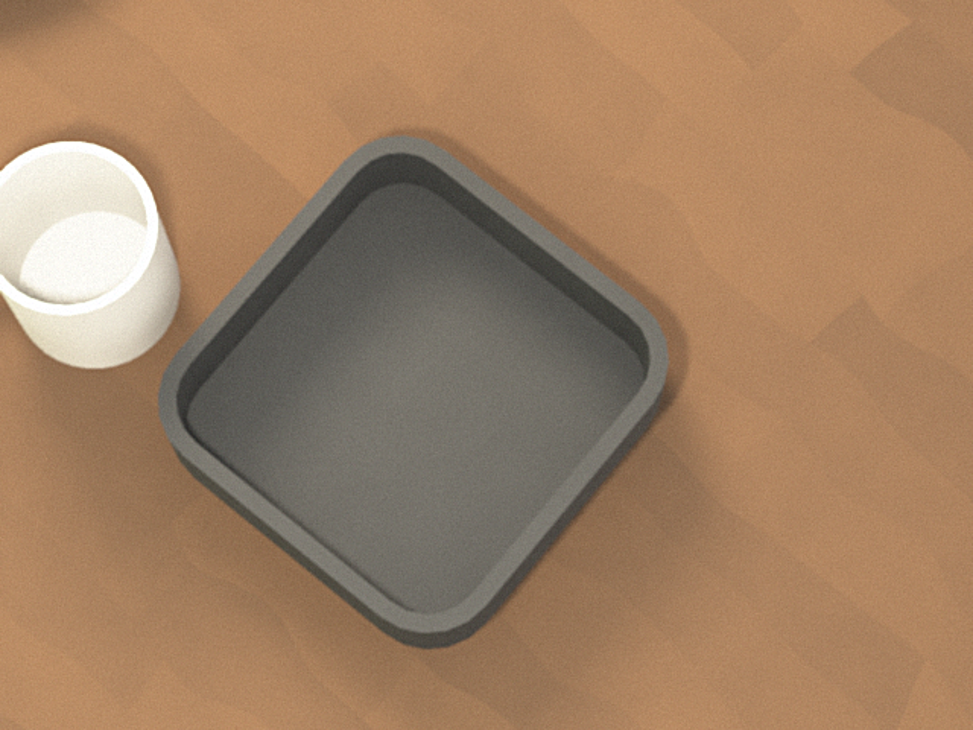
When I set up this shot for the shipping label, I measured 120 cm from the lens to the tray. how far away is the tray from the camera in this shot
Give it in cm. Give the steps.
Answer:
Depth = 120.0 cm (as stated)
No estimate is needed, so the answer is 120.0 cm.
